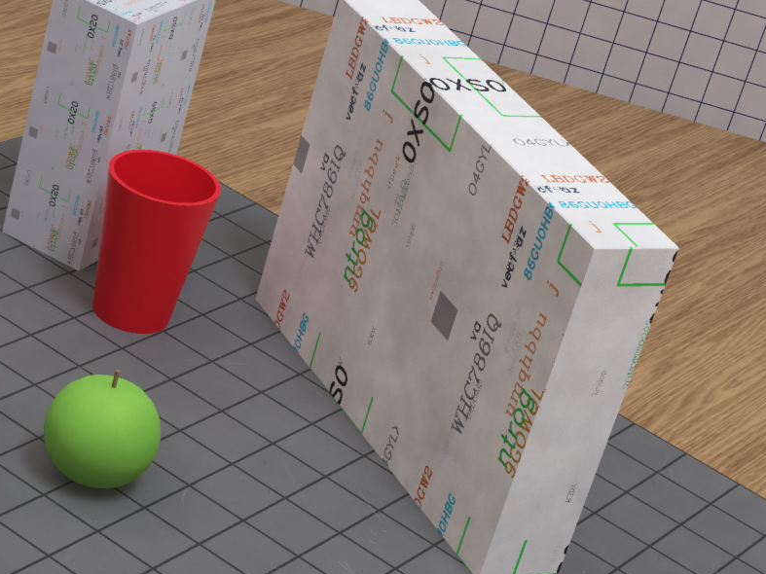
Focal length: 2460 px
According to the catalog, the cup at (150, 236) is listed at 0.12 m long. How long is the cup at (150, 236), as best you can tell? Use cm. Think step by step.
Physical span = 12.0 cm (your figure)
No estimate is needed, so the answer is 12.0 cm.
